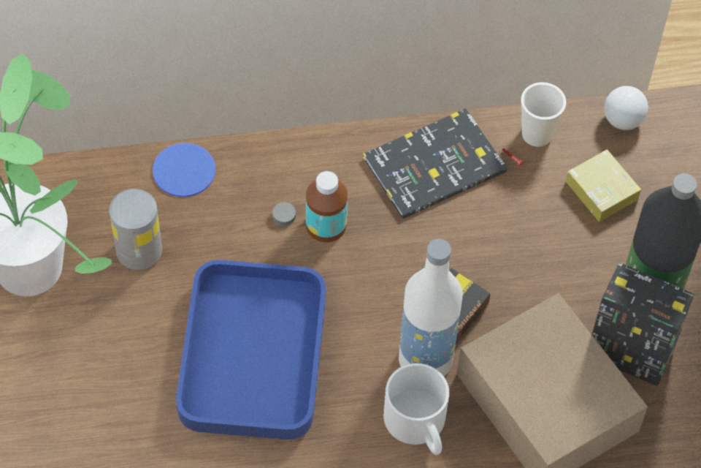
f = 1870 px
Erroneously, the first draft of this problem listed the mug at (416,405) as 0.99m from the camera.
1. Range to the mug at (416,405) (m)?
2.58m
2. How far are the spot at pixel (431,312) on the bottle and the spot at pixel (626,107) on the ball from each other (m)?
0.54m
